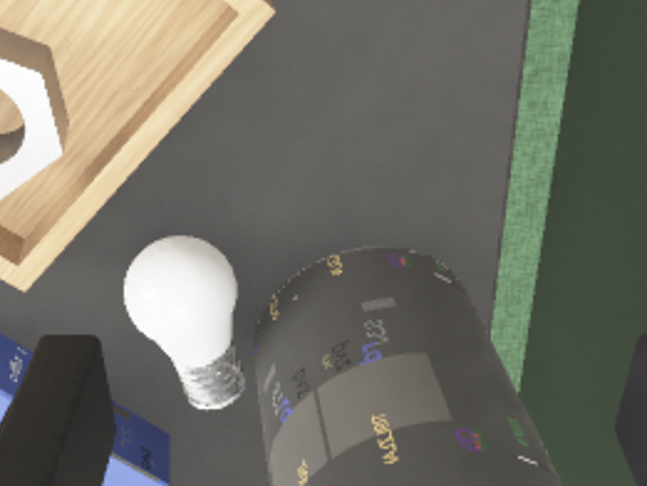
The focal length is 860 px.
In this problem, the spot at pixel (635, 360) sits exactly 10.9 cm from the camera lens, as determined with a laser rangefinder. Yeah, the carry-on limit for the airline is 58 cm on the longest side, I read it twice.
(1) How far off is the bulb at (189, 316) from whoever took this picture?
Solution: 20.9 cm
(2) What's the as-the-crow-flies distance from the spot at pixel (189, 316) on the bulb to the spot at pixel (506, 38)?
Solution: 10.3 cm
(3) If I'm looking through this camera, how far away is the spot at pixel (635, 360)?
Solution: 10.9 cm
